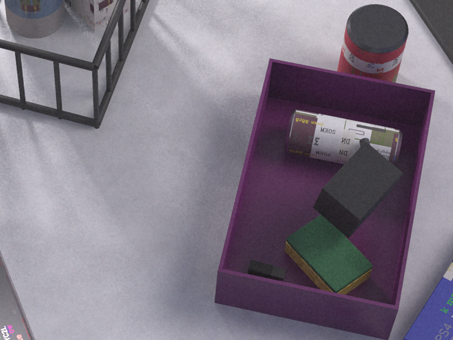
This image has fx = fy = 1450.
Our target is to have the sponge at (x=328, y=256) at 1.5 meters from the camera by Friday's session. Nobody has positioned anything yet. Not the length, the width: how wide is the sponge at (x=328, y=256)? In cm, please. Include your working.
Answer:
Depth ≈ 166.4 cm
Edges: (308, 276), (347, 238)
Size in pixels = √((347 - 308)² + (276 - 238)²) = 54 px
Physical size = depth × size in pixels / focal length = 166.4 × 54 / 1450 = 6.2 cm
